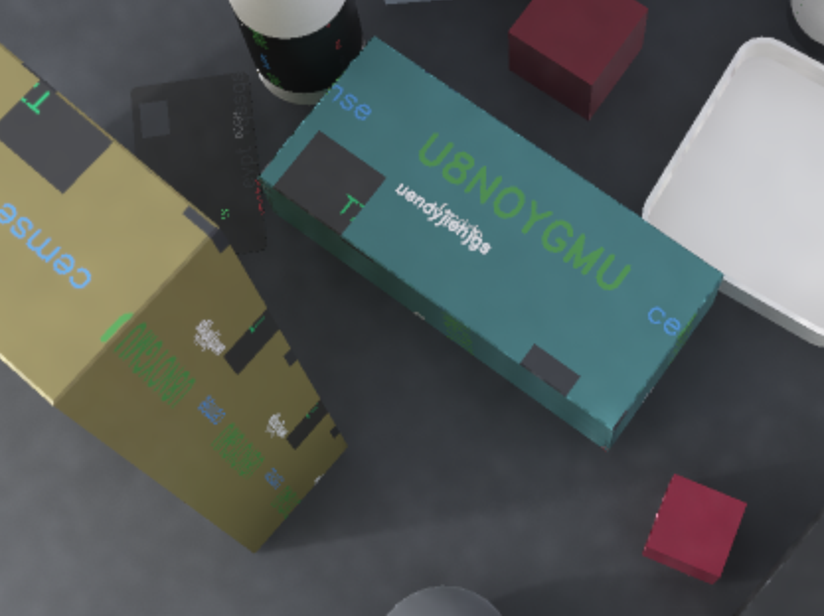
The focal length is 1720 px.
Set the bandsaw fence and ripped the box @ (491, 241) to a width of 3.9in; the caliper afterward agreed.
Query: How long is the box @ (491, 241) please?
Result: 8.3in
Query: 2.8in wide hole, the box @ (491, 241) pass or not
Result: no
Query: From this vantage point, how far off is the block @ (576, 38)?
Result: 34in
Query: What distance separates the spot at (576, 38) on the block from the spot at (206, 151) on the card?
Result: 8in
